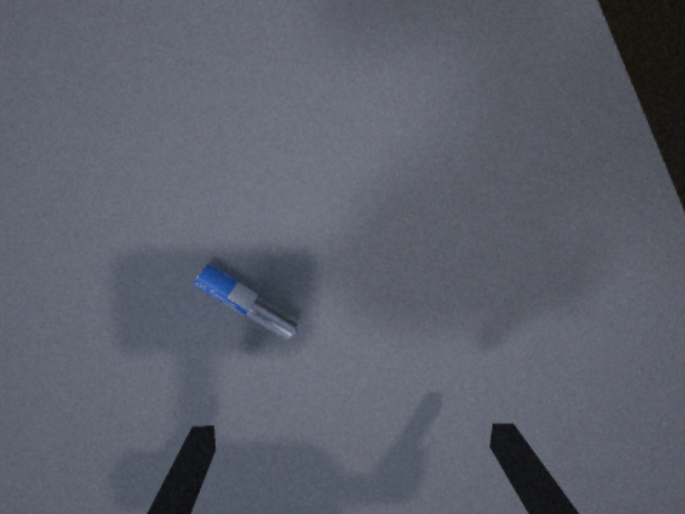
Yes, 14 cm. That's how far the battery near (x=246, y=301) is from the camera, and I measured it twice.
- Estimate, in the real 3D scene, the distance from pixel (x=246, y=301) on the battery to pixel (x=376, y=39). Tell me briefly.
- It comes to 10.7 cm.
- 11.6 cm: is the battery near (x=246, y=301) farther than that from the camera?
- yes
